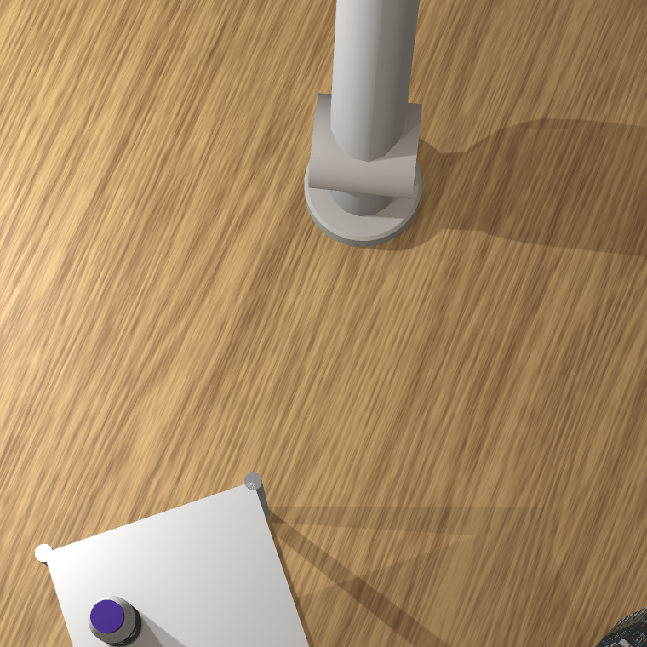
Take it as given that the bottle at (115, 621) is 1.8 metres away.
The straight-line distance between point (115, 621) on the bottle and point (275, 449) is 0.47 metres.
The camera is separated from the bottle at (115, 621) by 1.8 metres.
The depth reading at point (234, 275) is 2.28 metres.
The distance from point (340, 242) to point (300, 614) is 0.43 metres.
